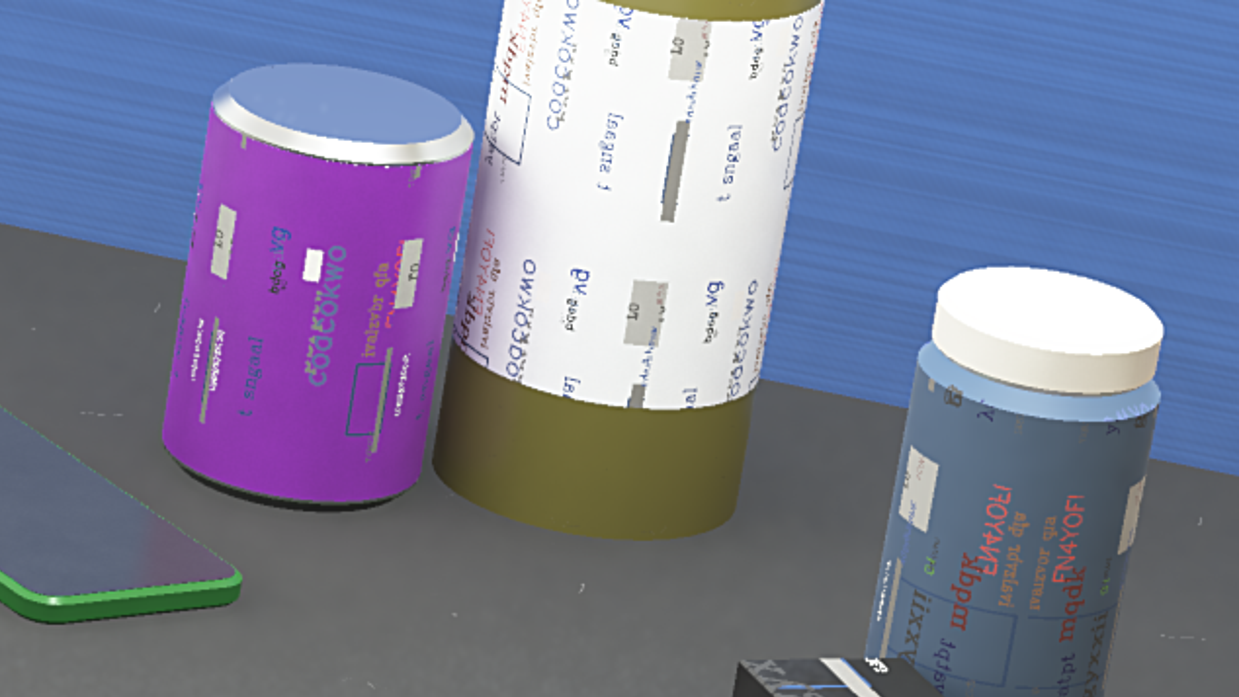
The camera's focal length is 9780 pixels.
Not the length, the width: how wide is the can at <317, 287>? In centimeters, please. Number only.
7
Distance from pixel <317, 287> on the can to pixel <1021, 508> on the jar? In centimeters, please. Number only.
24
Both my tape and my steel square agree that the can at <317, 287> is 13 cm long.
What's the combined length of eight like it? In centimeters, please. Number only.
104
